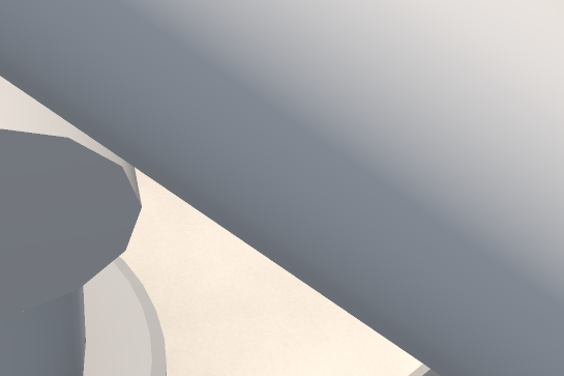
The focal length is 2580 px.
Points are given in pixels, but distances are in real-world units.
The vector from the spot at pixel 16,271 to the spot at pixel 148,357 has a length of 12.5 centimetres.
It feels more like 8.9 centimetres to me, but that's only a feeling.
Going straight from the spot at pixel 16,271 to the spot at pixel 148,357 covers 12.5 centimetres.
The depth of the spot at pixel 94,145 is 54.5 centimetres.
